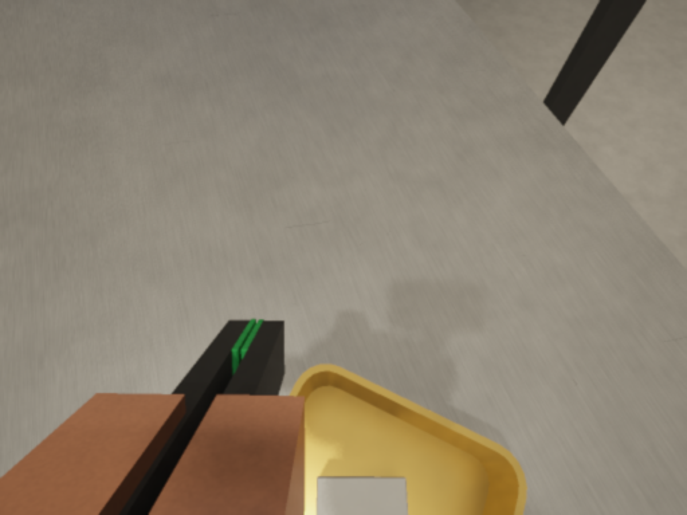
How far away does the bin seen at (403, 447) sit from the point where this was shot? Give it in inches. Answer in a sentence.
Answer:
It's roughly 11 in from the lens.
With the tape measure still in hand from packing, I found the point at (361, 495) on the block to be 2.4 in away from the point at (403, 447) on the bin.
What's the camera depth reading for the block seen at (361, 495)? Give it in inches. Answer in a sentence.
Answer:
It's 9.8 in away.
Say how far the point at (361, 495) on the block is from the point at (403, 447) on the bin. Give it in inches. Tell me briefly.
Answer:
2.4 in
